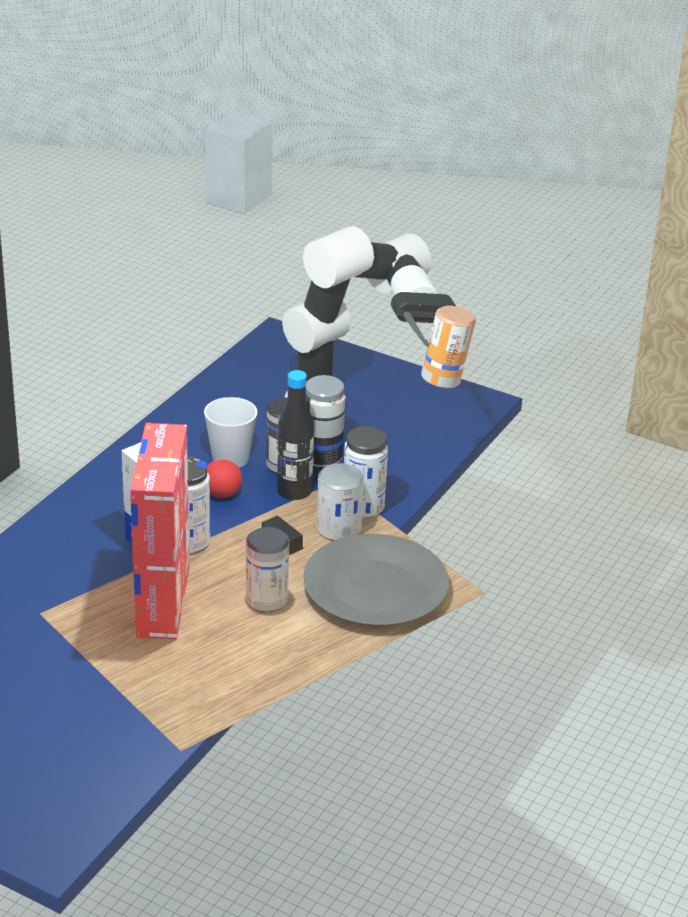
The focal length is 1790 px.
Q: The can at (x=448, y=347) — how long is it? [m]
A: 0.13 meters
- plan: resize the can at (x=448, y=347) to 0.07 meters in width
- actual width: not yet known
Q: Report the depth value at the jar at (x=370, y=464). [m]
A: 2.92 meters
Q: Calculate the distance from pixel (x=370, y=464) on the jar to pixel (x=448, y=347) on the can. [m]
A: 0.23 meters
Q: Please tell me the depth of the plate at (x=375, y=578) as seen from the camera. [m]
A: 2.85 meters
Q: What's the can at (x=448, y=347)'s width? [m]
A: 0.06 meters
